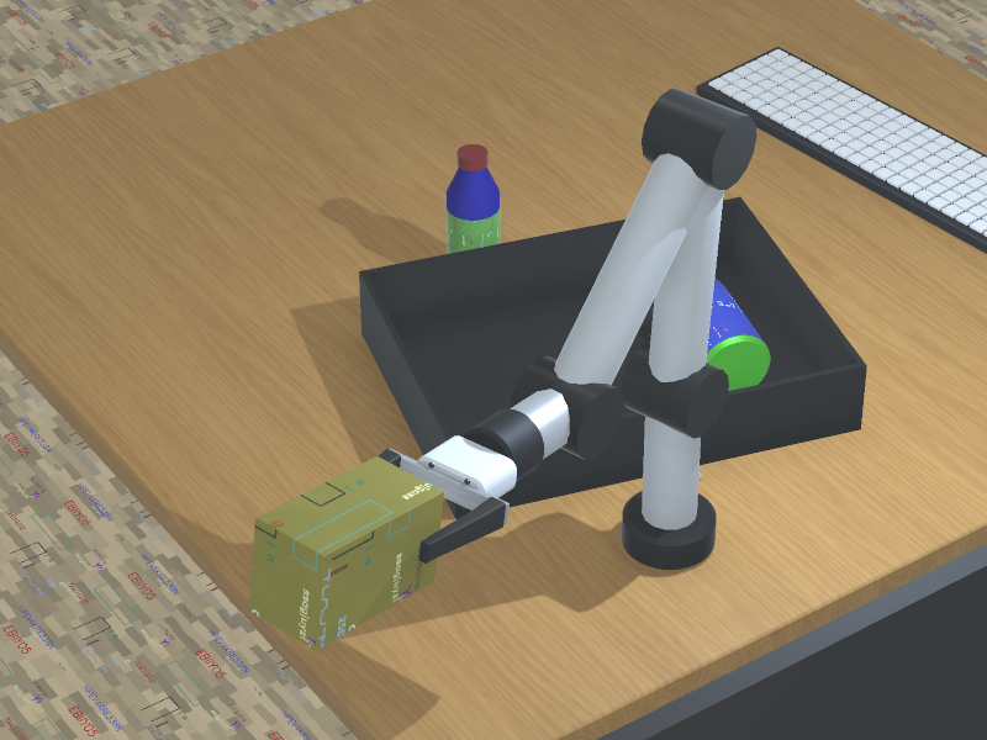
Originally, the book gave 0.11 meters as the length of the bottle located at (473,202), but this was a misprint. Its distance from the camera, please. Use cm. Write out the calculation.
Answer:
True size: about 10.4 cm
Edge pixels: (473, 144), (473, 248)
Size in pixels = 248 - 144 = 104 px
Focal length: about 2710 px
Depth = focal length * true size / size in pixels = 2710 * 10.4 / 104 = 271.0 cm
